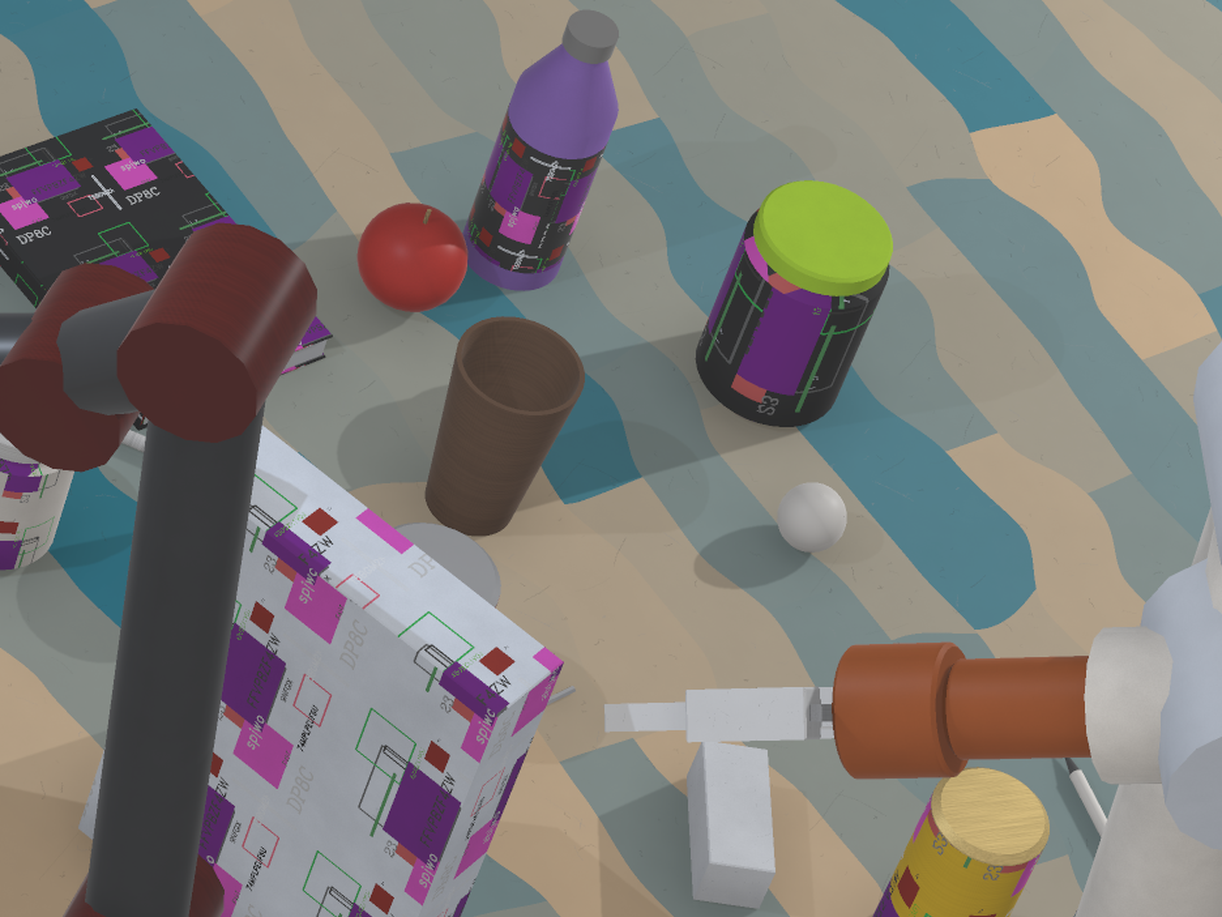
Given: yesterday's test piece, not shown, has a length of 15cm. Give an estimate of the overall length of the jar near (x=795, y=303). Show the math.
Distance from the camera: about 360.8 cm
Opposite edges: (748, 418), (843, 189)
Apparent size = sqrt((843 - 748)^2 + (418 - 189)^2) = 248 px
Focal length: about 6270 px
Real size = distance from the camera * apparent size / focal length = 360.8 * 248 / 6270 = 14.3 cm
